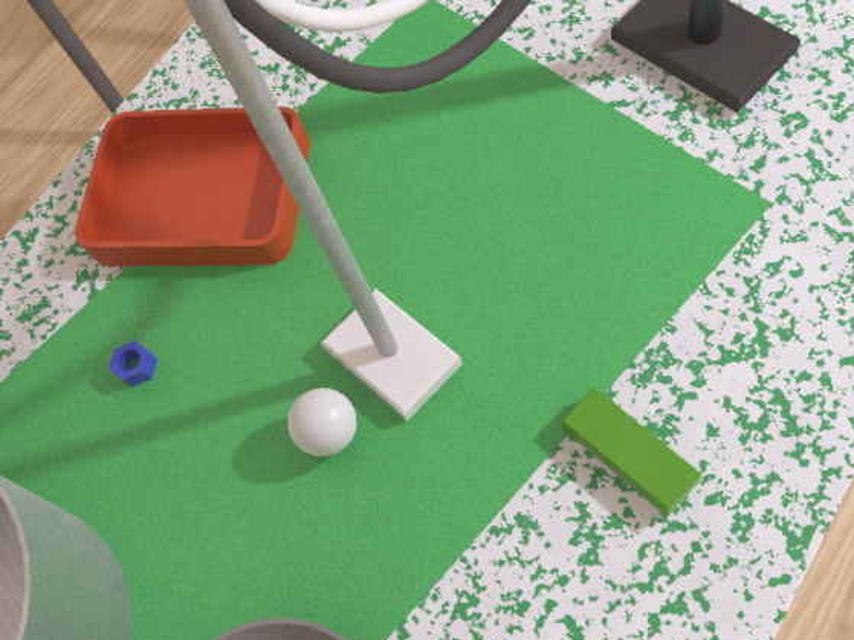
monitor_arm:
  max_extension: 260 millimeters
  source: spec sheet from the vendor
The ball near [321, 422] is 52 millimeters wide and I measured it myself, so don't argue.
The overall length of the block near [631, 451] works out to 107 millimeters.
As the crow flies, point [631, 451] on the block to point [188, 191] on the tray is 492 millimeters.
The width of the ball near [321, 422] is 52 millimeters.
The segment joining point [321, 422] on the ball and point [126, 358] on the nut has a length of 218 millimeters.
